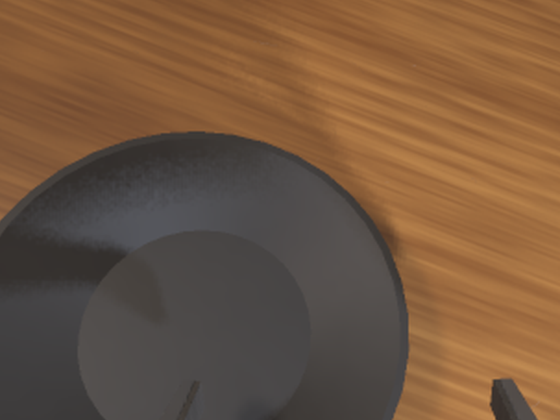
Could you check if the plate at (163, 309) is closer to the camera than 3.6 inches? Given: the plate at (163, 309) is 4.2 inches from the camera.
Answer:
no
